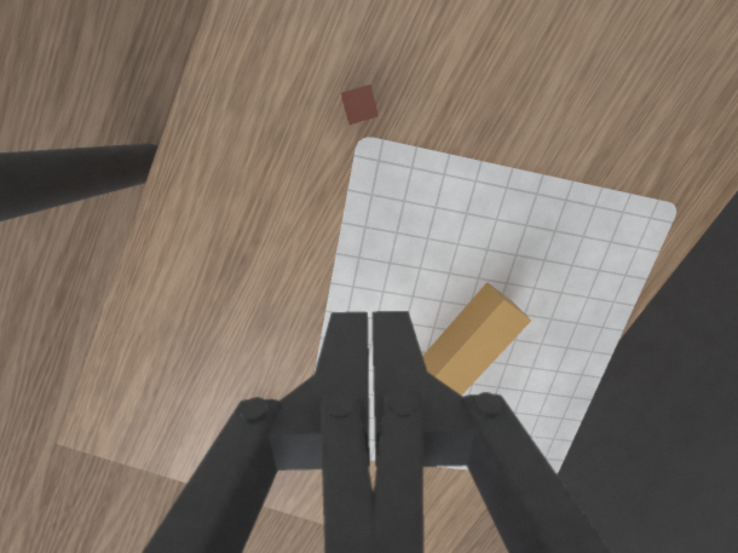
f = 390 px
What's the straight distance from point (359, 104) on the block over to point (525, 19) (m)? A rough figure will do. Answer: approximately 0.16 m
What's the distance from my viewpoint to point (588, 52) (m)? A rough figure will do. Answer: approximately 0.34 m
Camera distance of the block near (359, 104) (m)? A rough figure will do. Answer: approximately 0.32 m
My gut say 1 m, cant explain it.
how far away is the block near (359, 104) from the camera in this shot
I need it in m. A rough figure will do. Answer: approximately 0.32 m
